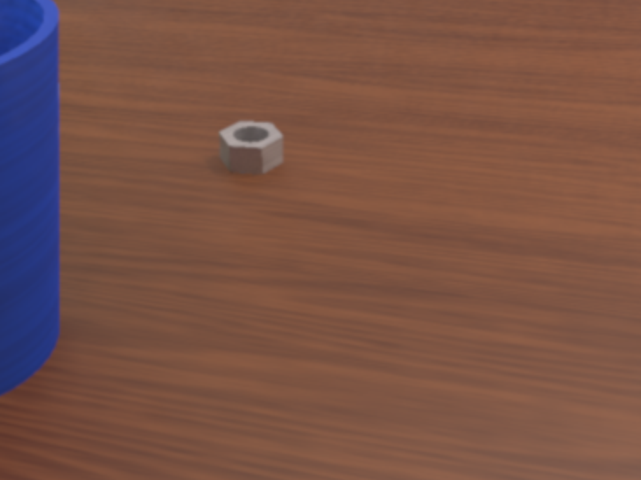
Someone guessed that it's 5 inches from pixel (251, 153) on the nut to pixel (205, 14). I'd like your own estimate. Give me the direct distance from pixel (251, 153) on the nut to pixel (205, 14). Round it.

around 7 inches

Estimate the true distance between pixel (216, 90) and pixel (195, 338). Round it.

around 6 inches

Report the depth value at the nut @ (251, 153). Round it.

around 11 inches

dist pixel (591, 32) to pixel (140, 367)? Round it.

around 12 inches

